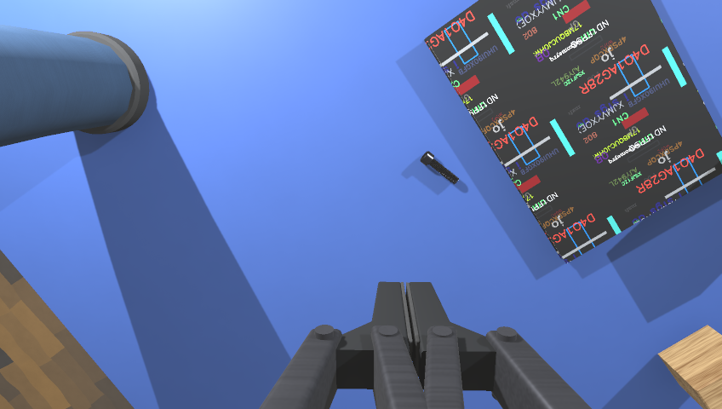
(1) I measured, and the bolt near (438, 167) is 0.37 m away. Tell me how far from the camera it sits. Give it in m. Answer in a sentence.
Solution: The z-distance from the camera to the bolt near (438, 167) is 0.37 m.
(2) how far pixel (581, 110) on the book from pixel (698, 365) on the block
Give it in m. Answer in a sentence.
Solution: A string stretched from pixel (581, 110) on the book to pixel (698, 365) on the block would measure 0.227 m.
